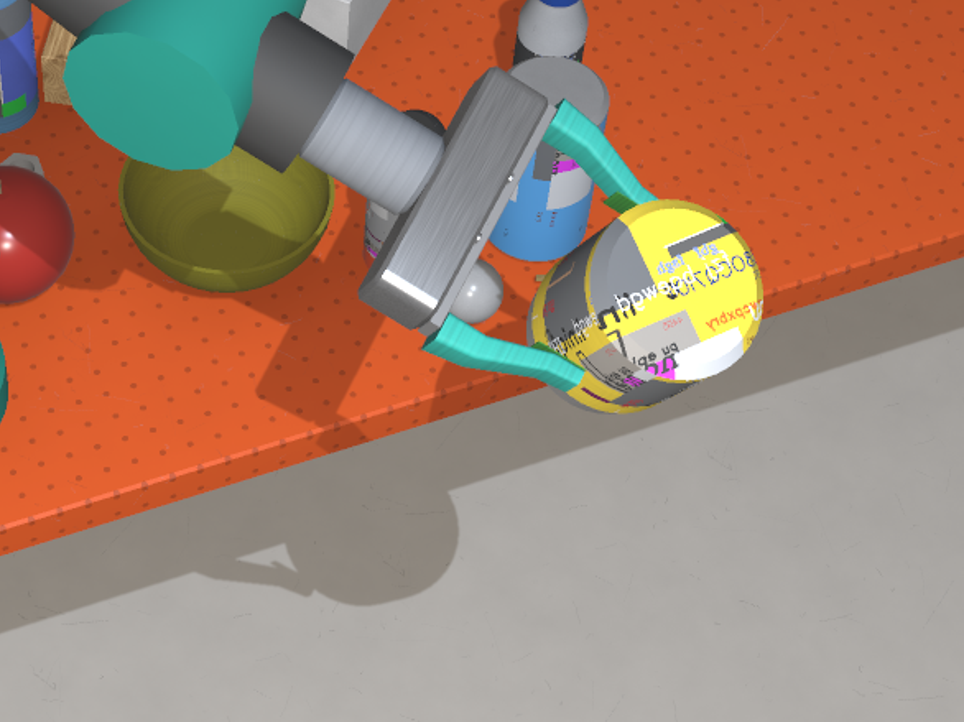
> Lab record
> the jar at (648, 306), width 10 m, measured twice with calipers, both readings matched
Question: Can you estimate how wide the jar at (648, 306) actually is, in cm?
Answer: 10 m can't be right. It looks like about 10 centimetres.

